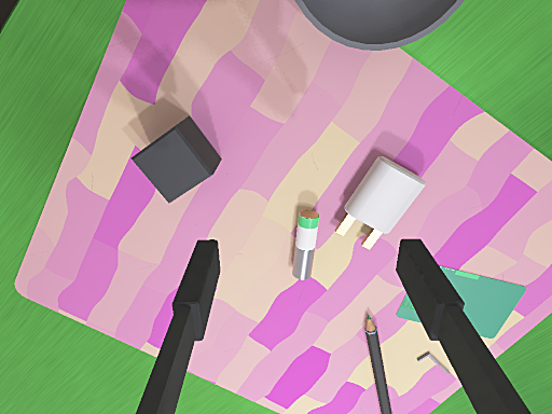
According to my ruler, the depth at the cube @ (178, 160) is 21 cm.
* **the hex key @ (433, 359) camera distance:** 30.9 cm.
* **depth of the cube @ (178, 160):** 21 cm.
